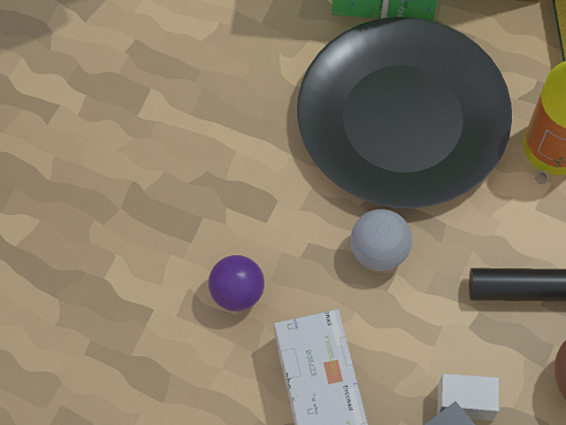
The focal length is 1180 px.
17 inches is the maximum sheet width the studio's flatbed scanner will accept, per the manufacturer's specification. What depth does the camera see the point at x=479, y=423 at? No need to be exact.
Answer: Roughly 34 inches
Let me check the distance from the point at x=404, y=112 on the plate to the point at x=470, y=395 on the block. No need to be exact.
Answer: Roughly 10 inches
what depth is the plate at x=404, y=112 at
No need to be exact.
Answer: Roughly 38 inches
